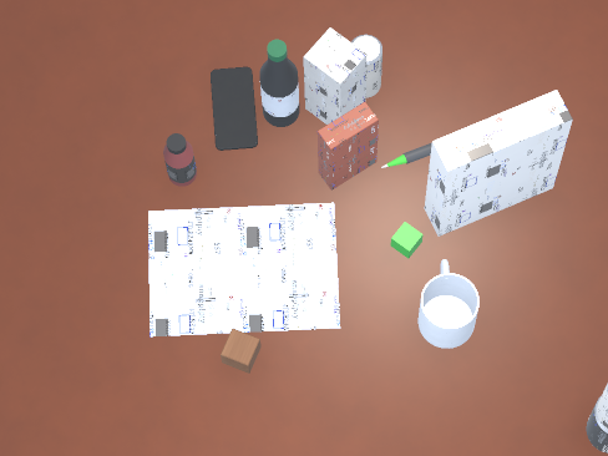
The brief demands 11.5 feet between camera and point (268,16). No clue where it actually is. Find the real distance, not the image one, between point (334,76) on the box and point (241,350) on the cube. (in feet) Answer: 1.5
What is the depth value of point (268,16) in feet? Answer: 10.4
